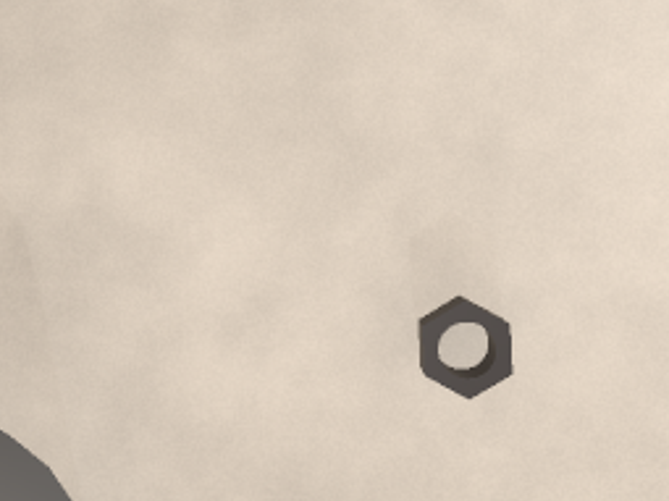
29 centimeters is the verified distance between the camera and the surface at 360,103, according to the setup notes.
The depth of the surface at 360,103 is 29 centimeters.
